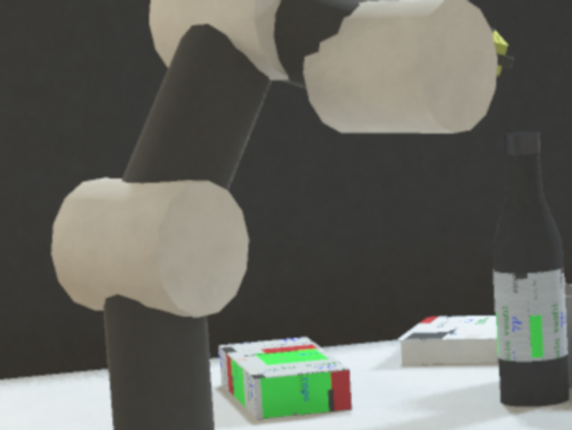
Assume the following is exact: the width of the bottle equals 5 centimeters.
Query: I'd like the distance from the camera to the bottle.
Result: 179 centimeters.
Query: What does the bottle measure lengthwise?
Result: 20 centimeters.
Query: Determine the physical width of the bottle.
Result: 5 centimeters.
